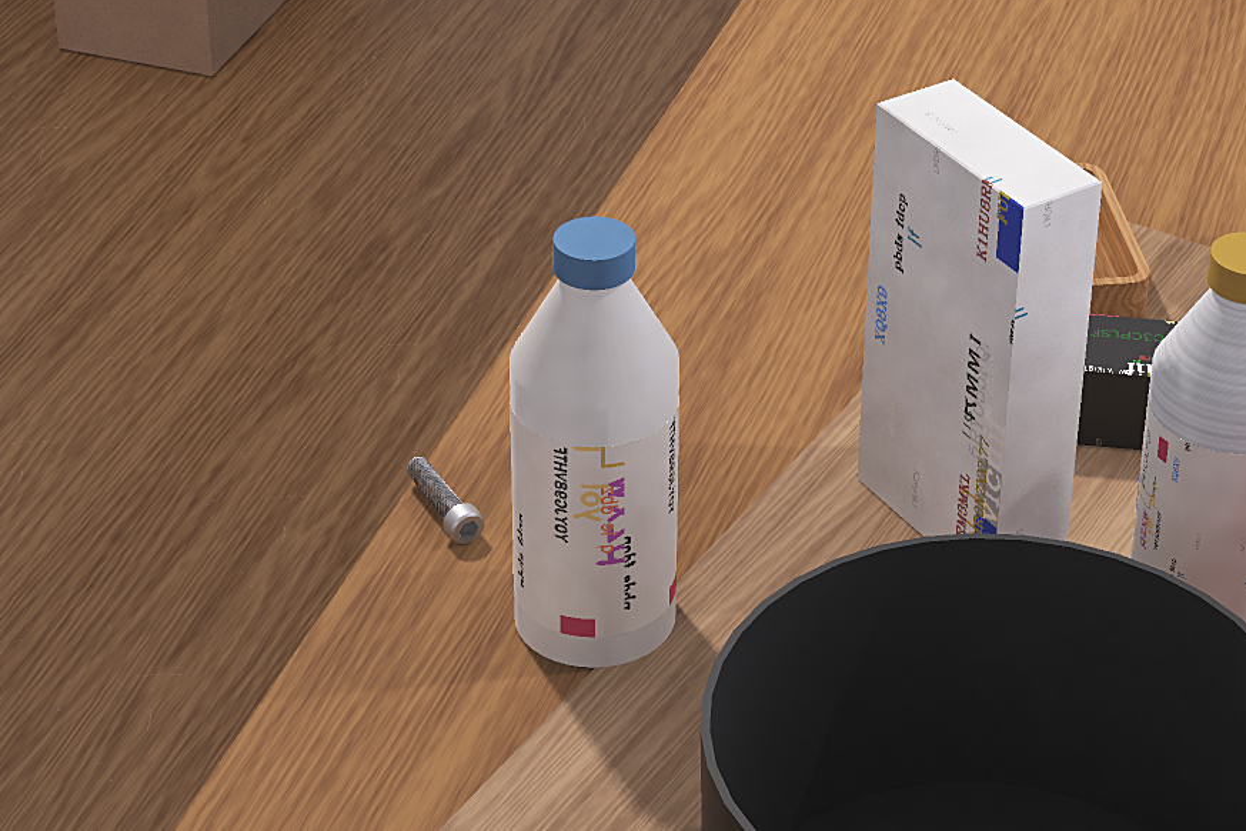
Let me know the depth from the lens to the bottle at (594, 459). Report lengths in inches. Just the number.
44.6
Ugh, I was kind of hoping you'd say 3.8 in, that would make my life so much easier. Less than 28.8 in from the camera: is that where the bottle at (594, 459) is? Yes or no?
no
